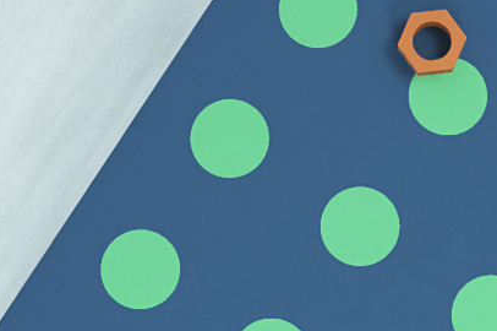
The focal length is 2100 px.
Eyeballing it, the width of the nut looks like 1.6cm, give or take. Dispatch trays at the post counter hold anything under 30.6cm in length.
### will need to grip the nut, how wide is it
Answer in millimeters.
13 mm.

